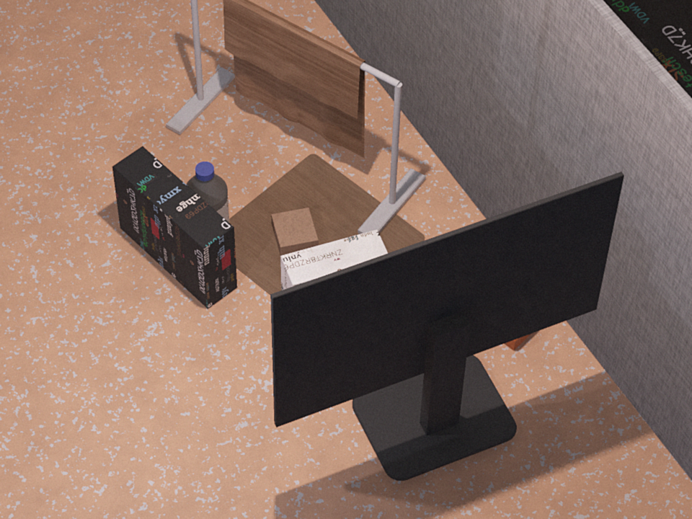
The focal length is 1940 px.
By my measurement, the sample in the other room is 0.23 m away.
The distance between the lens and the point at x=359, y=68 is 3.02 m.
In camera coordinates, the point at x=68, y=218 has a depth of 3.22 m.
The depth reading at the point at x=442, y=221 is 3.23 m.
